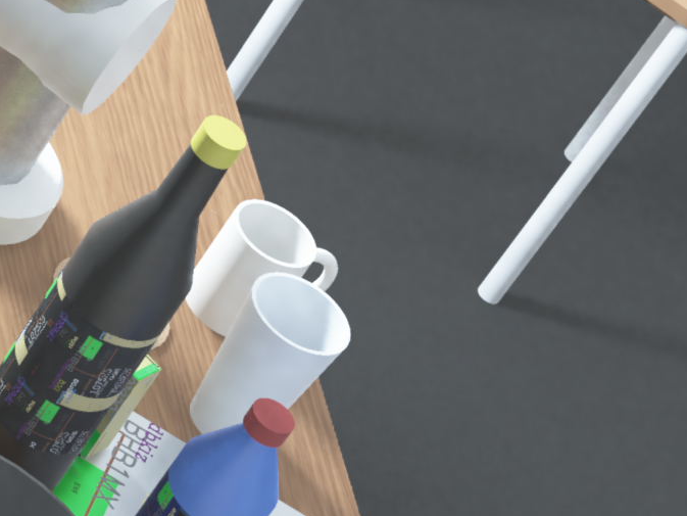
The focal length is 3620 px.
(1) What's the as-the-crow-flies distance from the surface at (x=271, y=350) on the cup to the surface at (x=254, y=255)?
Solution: 13 centimeters
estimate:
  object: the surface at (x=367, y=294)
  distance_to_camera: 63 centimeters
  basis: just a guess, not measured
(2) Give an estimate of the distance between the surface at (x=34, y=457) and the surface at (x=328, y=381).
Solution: 154 centimeters
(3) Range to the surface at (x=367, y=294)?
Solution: 405 centimeters
